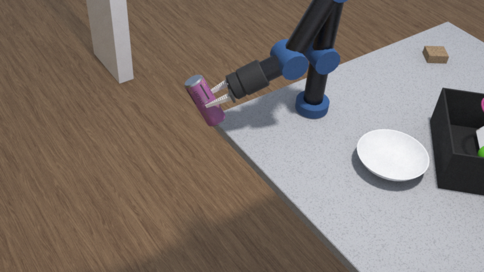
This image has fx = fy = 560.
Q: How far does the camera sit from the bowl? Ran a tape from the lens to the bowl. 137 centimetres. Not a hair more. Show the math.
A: Distance ≈ 137.0 cm, as given
No estimate is needed, so the answer is 137.0 cm.
